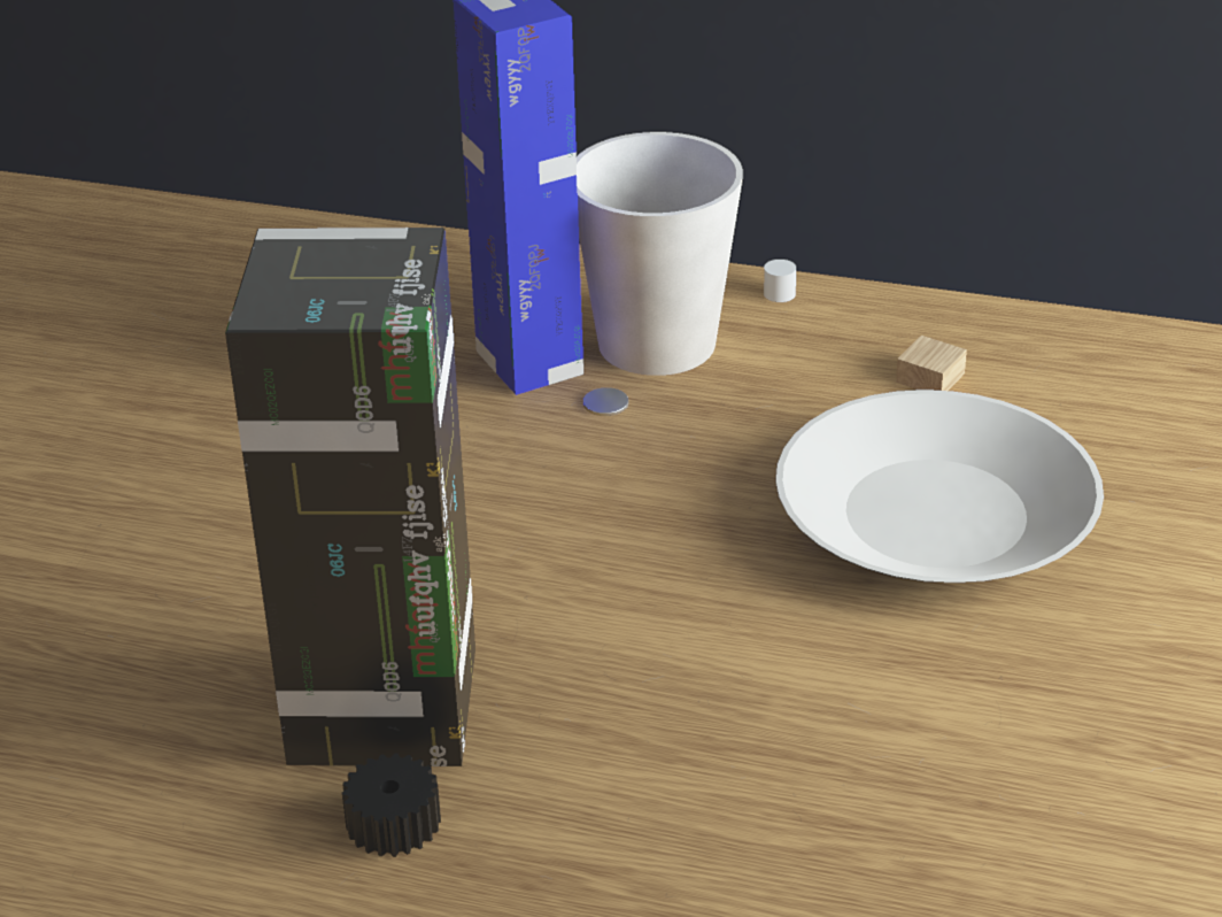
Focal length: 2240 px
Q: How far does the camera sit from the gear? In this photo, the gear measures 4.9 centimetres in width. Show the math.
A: Real size = 4.9 cm (your figure)
Edges: (345, 811), (439, 799)
Size in pixels = sqrt((439 - 345)**2 + (811 - 799)**2) = 95 px
Distance = focal length * real size / size in pixels = 2240 * 4.9 / 95 = 115.5 cm
